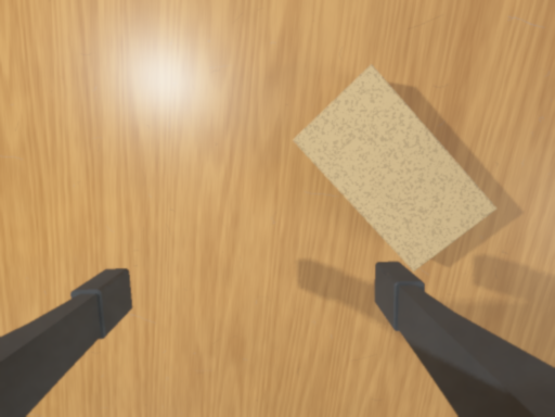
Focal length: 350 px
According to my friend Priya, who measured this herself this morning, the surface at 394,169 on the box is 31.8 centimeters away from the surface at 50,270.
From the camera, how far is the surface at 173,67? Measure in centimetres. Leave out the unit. 27.2
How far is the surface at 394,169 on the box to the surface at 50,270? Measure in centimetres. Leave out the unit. 31.8
